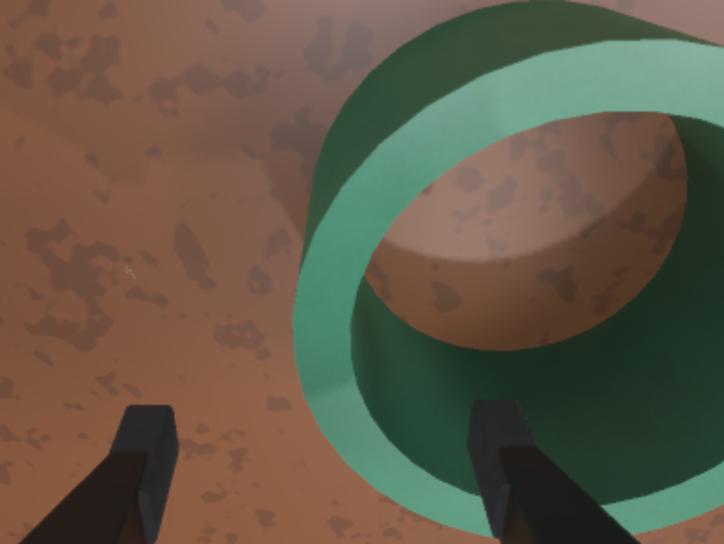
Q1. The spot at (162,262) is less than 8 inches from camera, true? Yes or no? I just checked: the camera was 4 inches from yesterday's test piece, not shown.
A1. Yes.

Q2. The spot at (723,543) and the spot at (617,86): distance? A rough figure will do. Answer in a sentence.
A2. The distance is about 7 inches.

